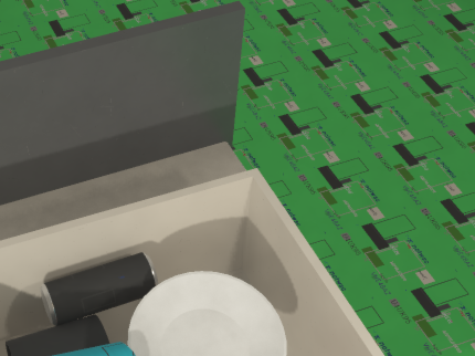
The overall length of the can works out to 14 cm.
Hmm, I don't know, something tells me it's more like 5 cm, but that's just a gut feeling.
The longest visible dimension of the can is 14 cm.
